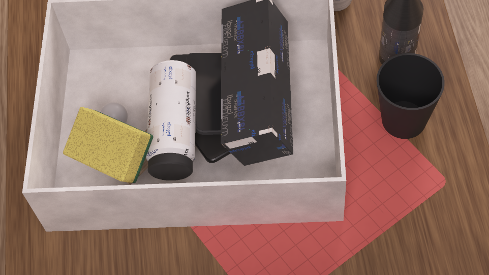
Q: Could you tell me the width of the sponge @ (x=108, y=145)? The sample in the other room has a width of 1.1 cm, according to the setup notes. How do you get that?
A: Depth ≈ 117.1 cm
Endpoints: (97, 169), (118, 120)
Apparent size = sqrt((118 - 97)^2 + (169 - 120)^2) = 53 px
Focal length ≈ 920 px
True size = depth * apparent size / focal length = 117.1 * 53 / 920 = 6.7 cm
